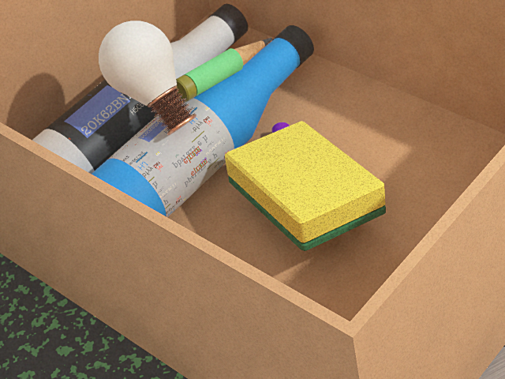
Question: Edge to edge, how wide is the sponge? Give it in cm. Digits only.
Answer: 7.2

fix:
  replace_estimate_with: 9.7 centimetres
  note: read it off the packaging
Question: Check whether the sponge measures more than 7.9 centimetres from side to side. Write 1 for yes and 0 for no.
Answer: 1

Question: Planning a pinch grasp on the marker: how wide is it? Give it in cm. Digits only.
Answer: 2.3

